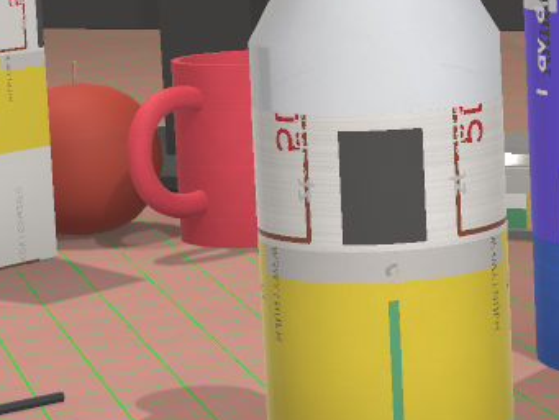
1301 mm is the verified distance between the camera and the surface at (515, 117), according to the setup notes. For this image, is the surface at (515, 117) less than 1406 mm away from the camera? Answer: Yes
